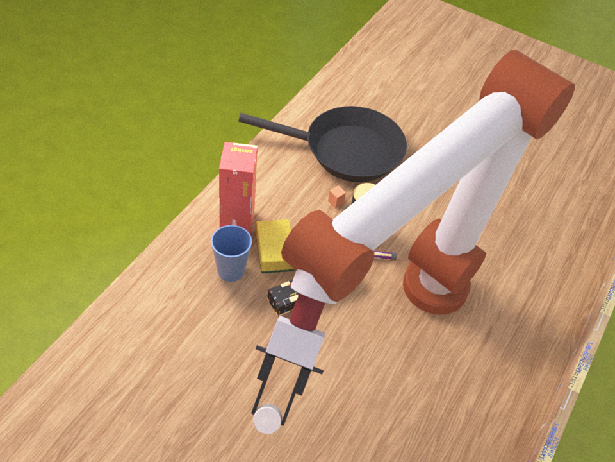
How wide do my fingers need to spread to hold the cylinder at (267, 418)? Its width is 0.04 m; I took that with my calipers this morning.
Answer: 0.04 m
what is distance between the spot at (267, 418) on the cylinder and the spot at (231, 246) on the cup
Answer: about 0.36 m
